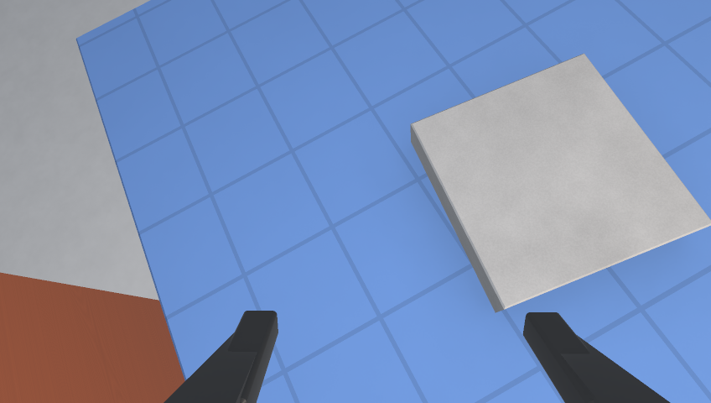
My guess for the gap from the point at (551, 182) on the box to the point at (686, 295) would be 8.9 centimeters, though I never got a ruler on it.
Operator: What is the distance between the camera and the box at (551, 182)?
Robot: approximately 19.1 centimeters
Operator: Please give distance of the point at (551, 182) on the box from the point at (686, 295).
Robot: approximately 8.1 centimeters
